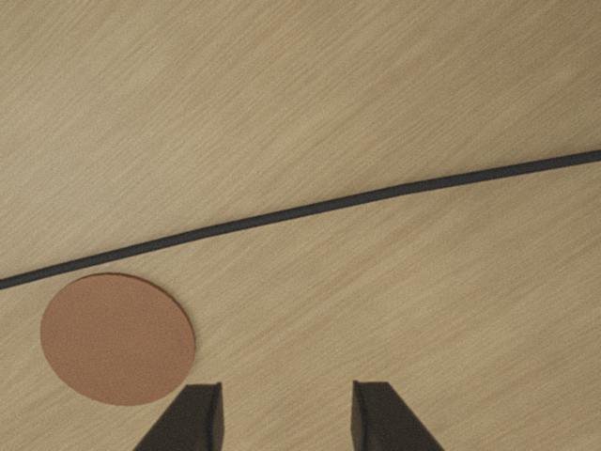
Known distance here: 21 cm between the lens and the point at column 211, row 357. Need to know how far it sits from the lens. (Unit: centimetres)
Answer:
21cm
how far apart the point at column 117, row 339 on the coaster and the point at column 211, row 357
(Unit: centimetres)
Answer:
4.3cm
